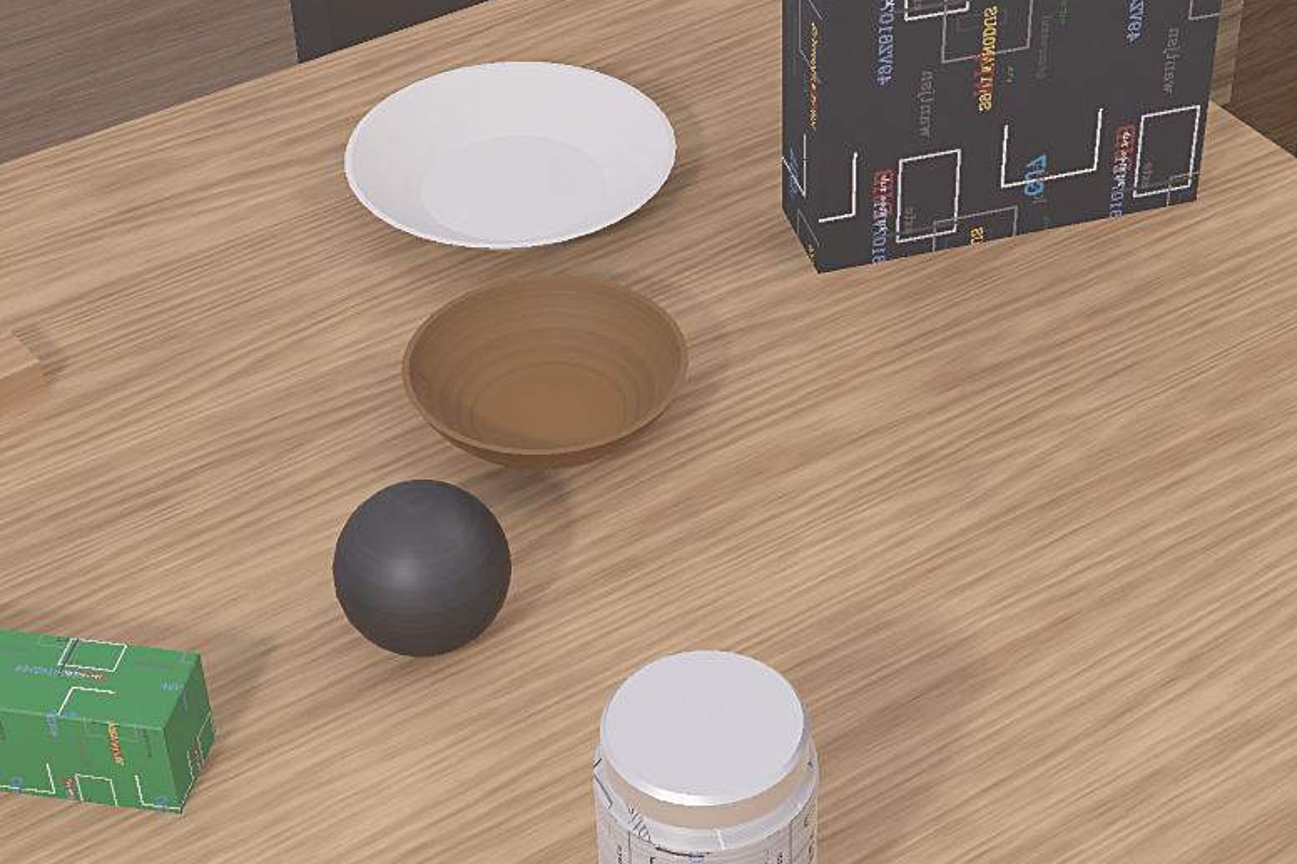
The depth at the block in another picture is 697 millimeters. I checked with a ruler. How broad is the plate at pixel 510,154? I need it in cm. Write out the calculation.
Depth ≈ 119.8 cm
Endpoints: (345, 156), (674, 156)
Apparent span = 674 - 345 = 329 px
Focal length ≈ 2570 px
Physical span = depth × apparent span / focal length = 119.8 × 329 / 2570 = 15.3 cm
